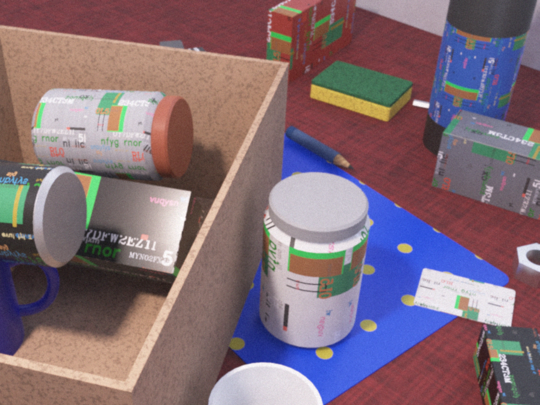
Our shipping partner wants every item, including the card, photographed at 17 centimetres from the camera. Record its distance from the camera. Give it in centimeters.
69.5 centimetres
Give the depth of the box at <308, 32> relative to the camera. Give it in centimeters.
101.6 centimetres
